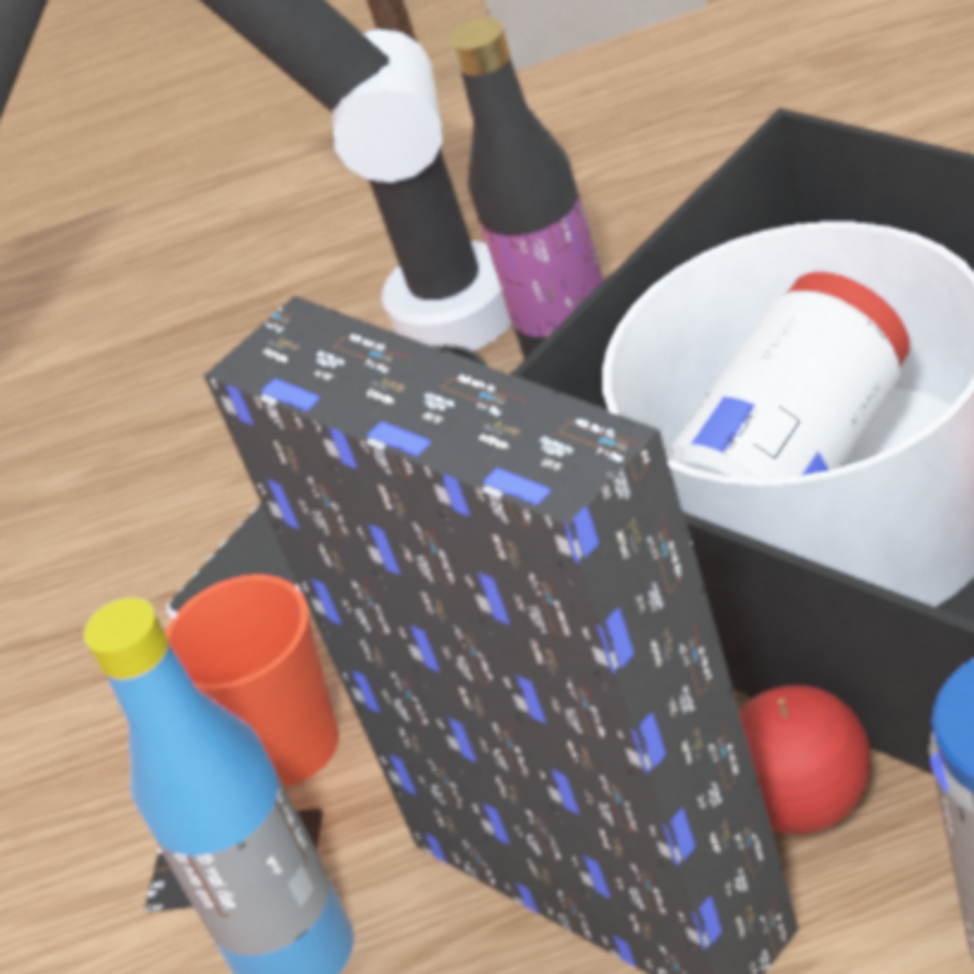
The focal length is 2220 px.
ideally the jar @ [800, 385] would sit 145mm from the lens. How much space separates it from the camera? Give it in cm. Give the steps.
Real span: about 7.4 cm
Edge pixels: (739, 352), (861, 437)
Span in the image = sqrt((861 - 739)^2 + (437 - 352)^2) = 149 px
Depth = focal length * real span / span in the image = 2220 * 7.4 / 149 = 110.3 cm
